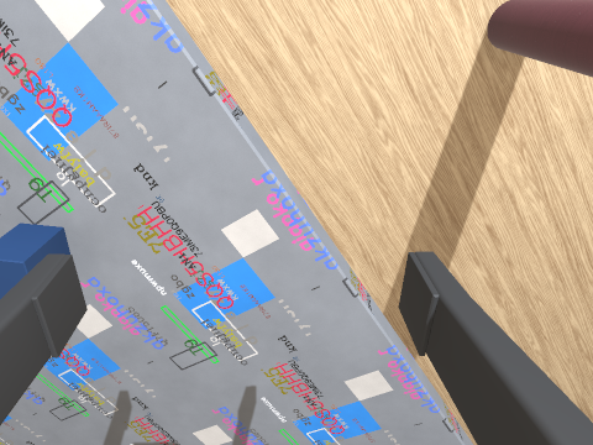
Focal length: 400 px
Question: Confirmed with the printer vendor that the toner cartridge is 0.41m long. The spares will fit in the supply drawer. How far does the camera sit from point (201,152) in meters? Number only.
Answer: 0.298

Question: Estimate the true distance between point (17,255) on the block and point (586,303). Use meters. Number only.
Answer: 1.297

